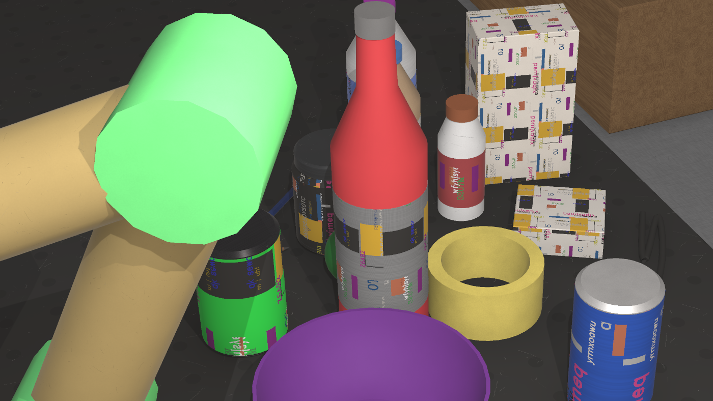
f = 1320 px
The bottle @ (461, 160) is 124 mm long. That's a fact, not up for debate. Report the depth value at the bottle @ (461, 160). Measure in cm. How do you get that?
Actual size = 12.4 cm (from the question)
Endpoints: (461, 94), (461, 220)
Apparent size = 220 - 94 = 126 px
Depth = focal length * actual size / apparent size = 1320 * 12.4 / 126 = 129.9 cm
